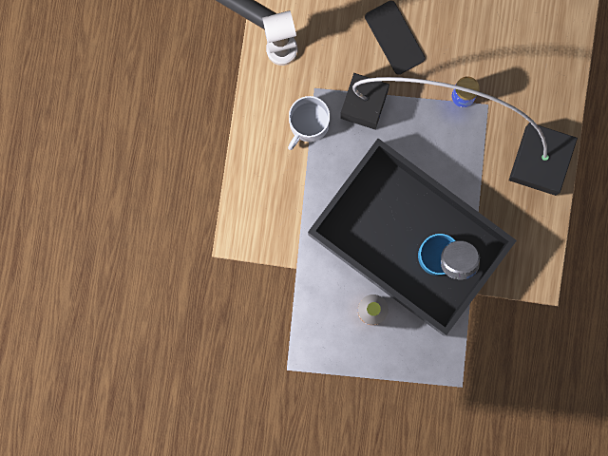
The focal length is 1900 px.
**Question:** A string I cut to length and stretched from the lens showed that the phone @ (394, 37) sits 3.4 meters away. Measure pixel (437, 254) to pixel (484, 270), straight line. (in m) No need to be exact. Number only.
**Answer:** 0.1

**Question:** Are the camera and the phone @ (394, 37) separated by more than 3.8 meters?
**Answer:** nope

